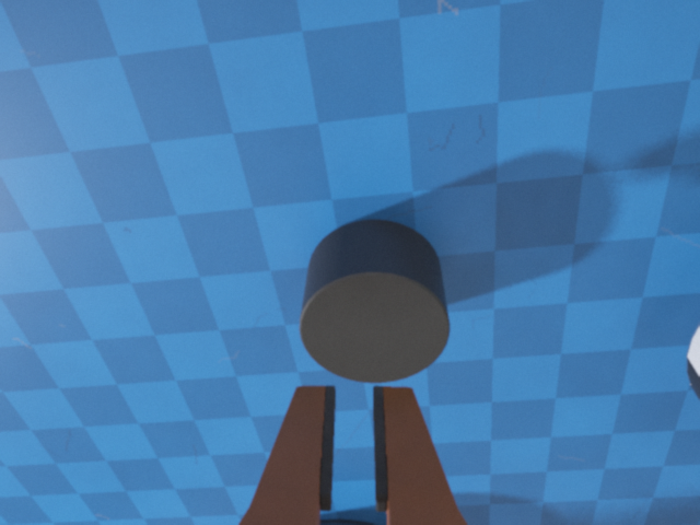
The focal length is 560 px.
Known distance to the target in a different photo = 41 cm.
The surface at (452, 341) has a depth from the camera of 18.2 cm.
